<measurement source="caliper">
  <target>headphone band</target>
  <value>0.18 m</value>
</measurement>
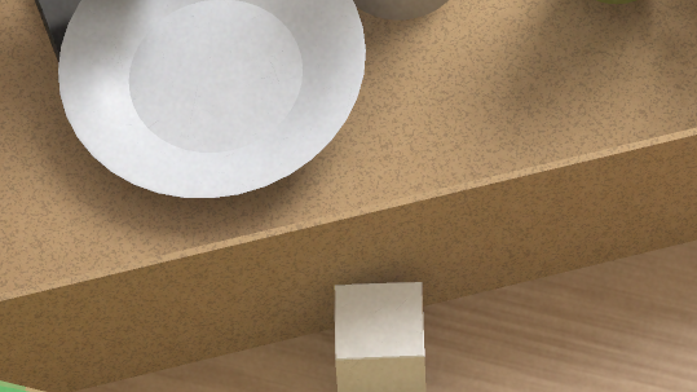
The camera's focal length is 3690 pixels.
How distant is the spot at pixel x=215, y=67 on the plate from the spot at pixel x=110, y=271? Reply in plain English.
They're about 0.25 m apart.
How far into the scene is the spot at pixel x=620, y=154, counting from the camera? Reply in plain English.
Approximately 2.26 m.
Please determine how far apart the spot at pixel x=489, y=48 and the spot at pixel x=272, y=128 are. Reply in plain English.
That's roughly 0.16 m.
